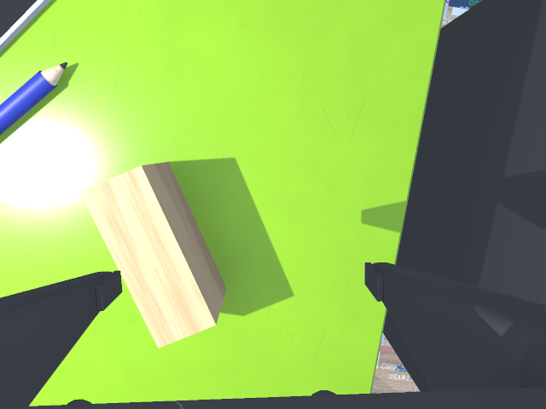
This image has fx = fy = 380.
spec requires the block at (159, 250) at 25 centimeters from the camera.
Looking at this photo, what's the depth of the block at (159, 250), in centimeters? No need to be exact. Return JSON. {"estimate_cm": 22}
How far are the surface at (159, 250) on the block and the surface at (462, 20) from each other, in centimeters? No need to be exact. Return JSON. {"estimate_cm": 70}
